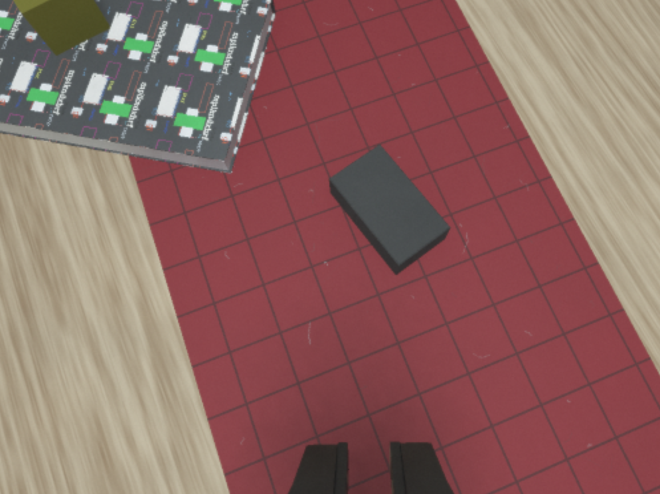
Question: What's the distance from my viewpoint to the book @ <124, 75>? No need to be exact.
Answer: 15 inches

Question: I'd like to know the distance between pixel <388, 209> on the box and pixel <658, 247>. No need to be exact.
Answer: 7 inches

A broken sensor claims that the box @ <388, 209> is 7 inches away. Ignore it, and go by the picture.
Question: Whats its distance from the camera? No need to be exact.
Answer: 13 inches

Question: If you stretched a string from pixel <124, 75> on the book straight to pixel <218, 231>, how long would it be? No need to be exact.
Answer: 5 inches

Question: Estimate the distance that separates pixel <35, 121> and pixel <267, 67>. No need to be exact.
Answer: 6 inches

